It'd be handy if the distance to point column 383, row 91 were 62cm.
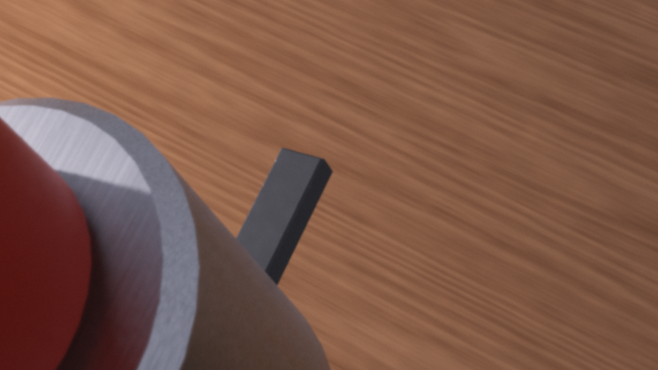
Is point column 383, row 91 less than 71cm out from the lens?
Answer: Yes
